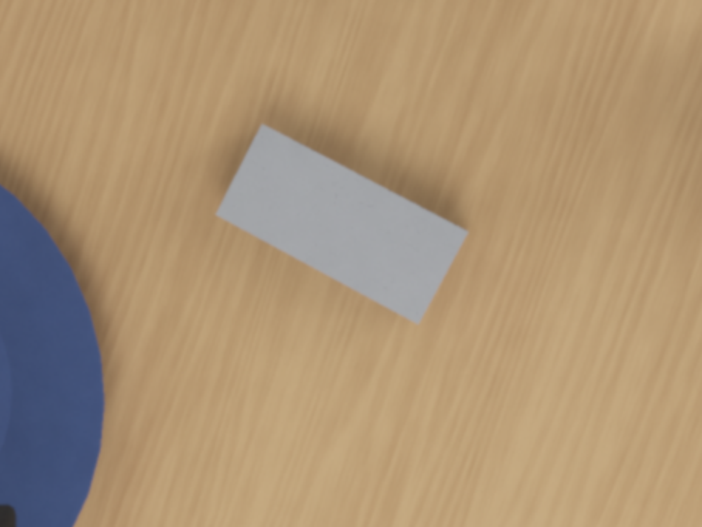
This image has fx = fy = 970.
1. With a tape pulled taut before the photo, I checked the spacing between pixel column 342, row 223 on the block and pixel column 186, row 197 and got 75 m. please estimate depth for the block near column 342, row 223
about 375 millimeters
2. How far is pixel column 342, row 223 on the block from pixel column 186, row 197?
It looks closer to 75 millimeters, so I'd double-check that 75 m.
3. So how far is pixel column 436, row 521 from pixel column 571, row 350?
about 89 millimeters
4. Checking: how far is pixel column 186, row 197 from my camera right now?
about 409 millimeters
